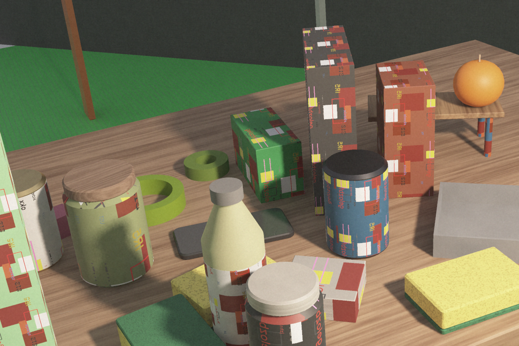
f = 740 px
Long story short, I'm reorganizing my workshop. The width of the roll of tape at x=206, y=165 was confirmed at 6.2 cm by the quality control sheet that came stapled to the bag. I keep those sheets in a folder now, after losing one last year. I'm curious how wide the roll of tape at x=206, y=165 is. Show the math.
Real span ≈ 6.2 cm (given)
So the width is 6.2 cm.
